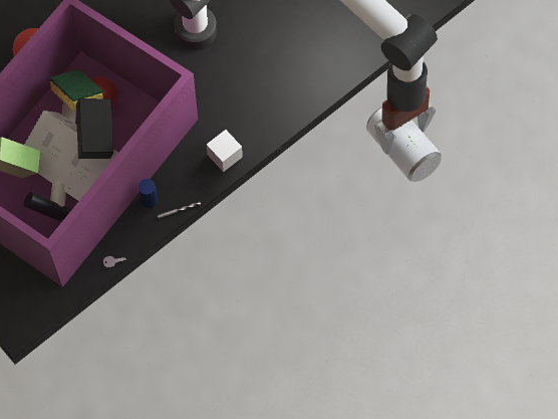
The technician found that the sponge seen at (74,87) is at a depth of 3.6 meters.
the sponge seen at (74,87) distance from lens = 3.6 meters
